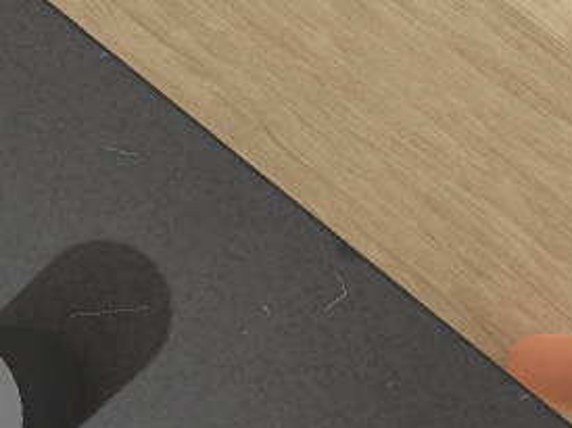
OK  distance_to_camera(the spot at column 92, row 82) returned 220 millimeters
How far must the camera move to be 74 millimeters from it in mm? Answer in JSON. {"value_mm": 146}
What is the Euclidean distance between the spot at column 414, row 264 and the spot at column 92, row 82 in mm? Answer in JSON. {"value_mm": 678}
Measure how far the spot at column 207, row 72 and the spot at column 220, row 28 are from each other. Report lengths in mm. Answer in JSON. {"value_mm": 52}
